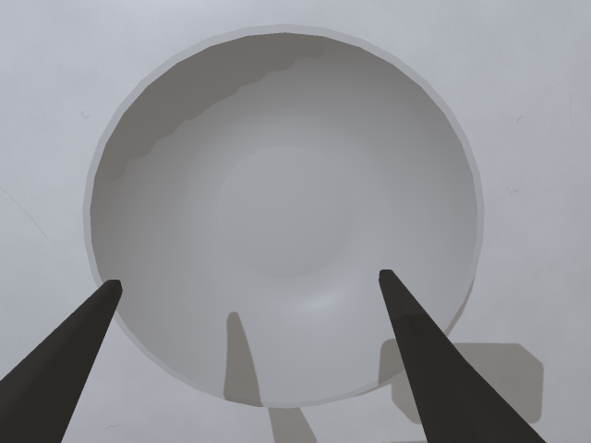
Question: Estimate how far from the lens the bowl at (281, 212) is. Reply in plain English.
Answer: Its depth is about 8.6 inches.

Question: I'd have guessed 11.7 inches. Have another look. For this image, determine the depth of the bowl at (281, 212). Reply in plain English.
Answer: Around 8.6 inches.

